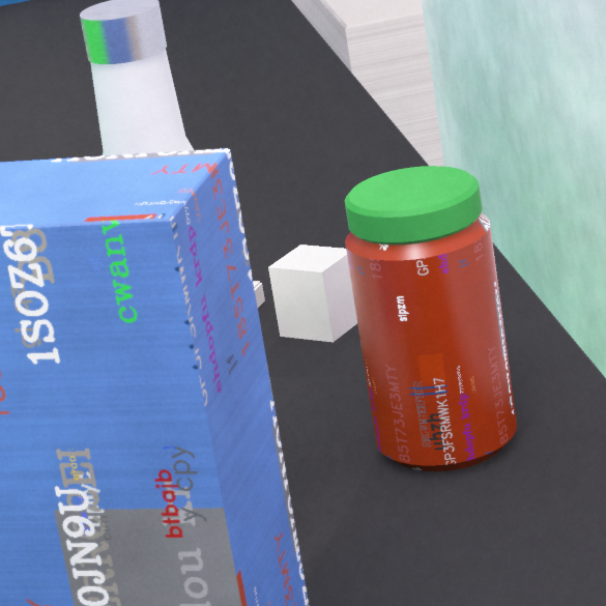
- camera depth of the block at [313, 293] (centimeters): 114
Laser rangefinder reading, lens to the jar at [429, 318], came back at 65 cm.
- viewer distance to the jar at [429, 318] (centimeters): 65
